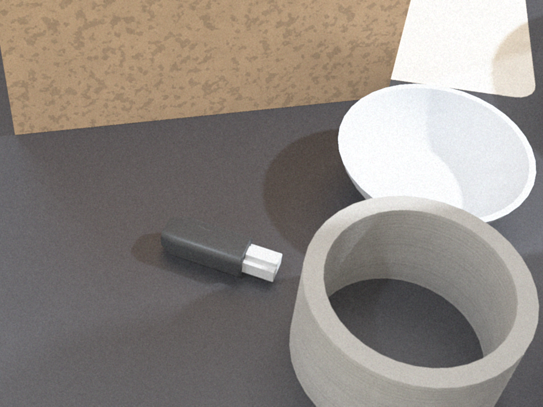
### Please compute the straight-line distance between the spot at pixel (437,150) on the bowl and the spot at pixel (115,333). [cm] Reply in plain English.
Just about 19.3 cm.

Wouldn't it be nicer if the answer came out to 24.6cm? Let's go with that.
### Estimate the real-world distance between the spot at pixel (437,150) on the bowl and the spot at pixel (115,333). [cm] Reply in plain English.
Straight line: 19.3 cm.

